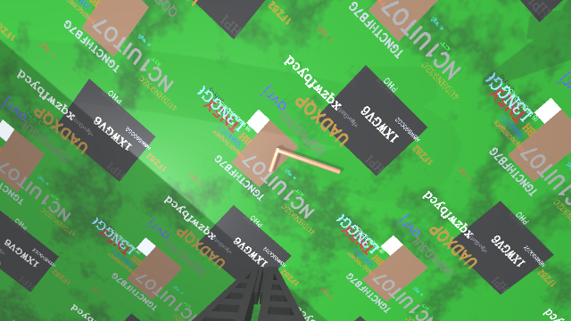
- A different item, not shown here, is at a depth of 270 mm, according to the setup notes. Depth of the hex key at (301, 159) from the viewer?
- The camera sees the hex key at (301, 159) at a depth of 227 mm.
